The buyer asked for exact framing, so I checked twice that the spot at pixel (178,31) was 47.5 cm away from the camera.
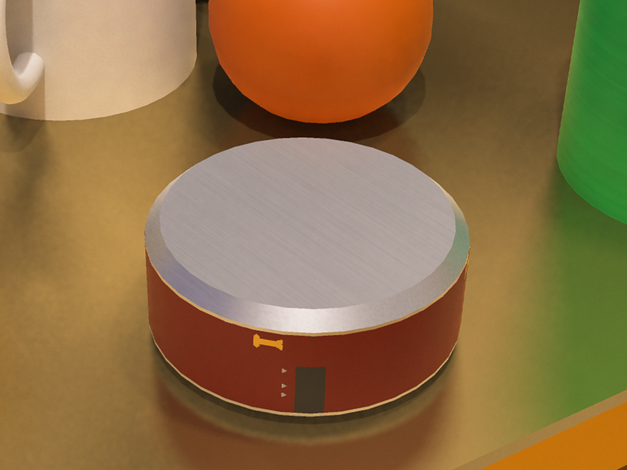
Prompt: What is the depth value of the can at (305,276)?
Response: 34.4 cm

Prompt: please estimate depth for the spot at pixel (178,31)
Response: 47.5 cm

